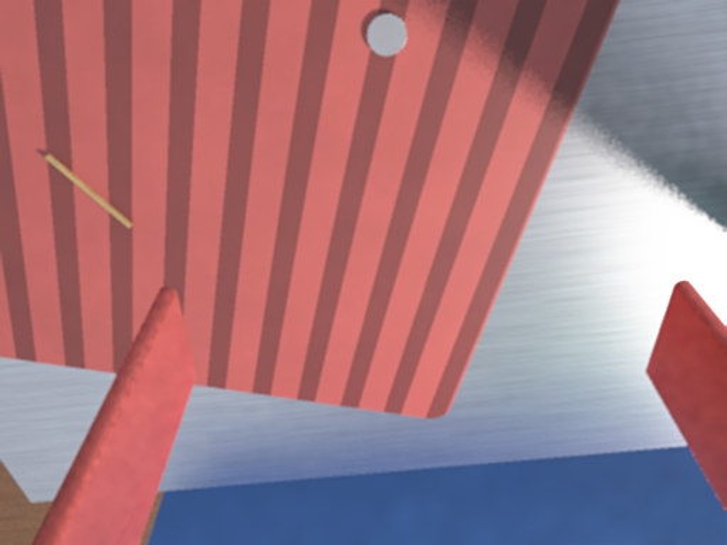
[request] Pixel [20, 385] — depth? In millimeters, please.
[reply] ~424 millimeters
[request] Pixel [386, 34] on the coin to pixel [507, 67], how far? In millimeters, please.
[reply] ~64 millimeters
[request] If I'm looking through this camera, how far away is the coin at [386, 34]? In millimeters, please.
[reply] ~291 millimeters
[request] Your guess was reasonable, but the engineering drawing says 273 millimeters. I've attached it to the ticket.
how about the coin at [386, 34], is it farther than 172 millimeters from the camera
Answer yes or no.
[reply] yes
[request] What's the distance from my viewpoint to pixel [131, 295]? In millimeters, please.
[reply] ~356 millimeters
